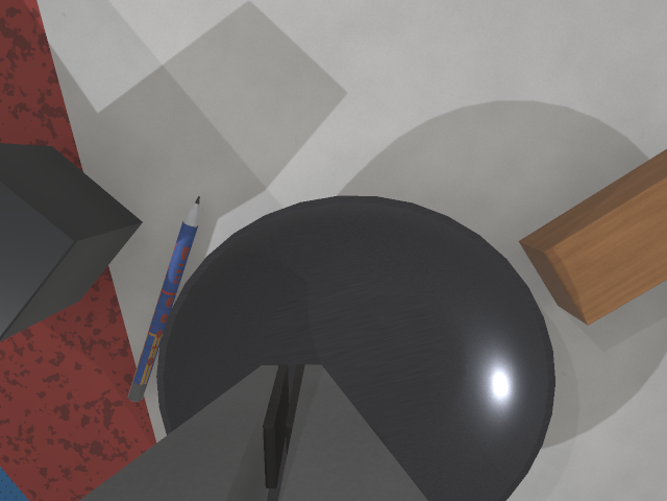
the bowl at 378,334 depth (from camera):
221 millimeters
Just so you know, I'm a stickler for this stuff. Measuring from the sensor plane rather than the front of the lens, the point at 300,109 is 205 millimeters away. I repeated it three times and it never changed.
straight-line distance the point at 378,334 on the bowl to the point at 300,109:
117 millimeters
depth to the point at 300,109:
205 millimeters
